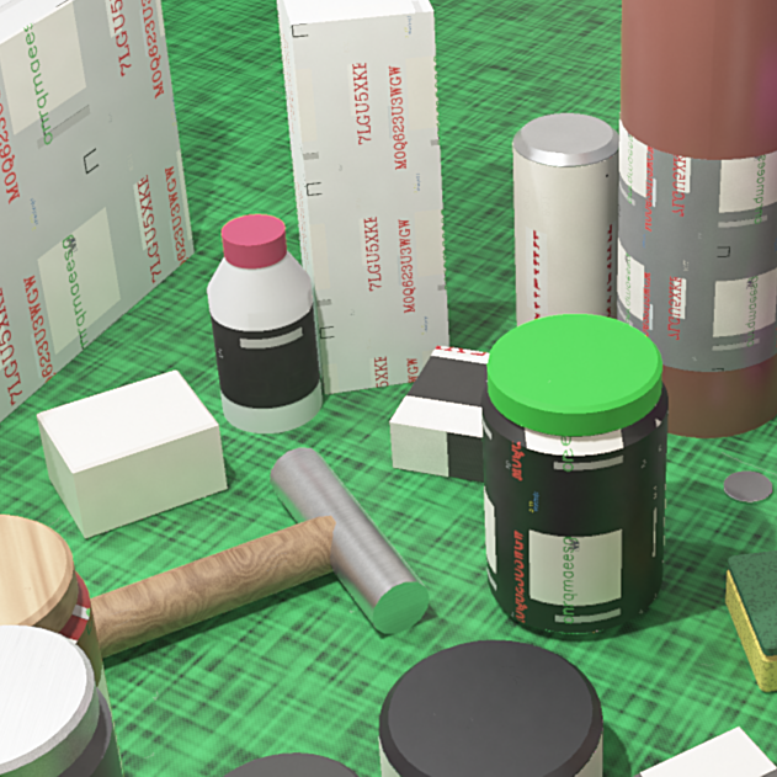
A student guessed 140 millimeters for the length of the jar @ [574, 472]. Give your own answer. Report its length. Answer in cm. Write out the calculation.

Depth ≈ 72.9 cm
Edge pixels: (575, 314), (575, 633)
Apparent span = 633 − 314 = 319 px
Focal length ≈ 1730 px
Actual span = depth × apparent span / focal length = 72.9 × 319 / 1730 = 13.4 cm
